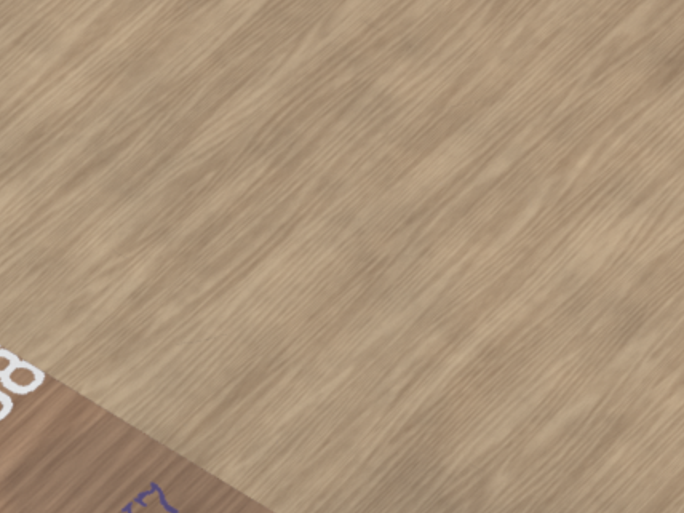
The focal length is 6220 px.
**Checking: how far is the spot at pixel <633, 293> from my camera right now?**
Depth: 3.36 m.

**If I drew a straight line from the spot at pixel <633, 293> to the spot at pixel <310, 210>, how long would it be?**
The distance is about 0.18 m.

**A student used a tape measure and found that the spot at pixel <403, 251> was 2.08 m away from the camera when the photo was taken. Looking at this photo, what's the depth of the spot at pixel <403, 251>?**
It's 2.08 m away.

